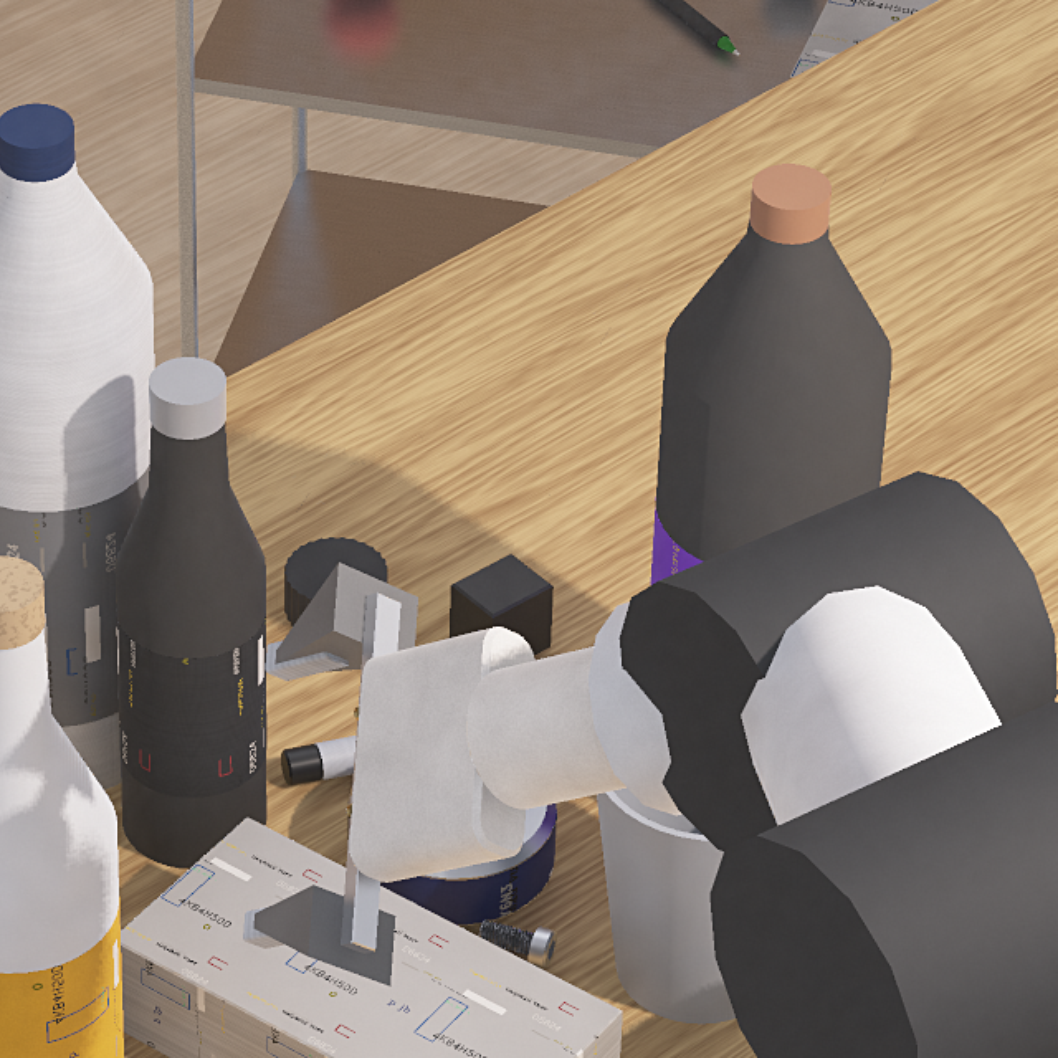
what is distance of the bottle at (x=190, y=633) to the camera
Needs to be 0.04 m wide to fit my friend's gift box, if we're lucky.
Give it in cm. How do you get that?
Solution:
Real span ≈ 5.9 cm
Edge pixels: (116, 613), (265, 613)
Apparent span = 265 - 116 = 149 px
Focal length ≈ 4980 px
Depth = focal length * real span / apparent span = 4980 * 5.9 / 149 = 197.2 cm
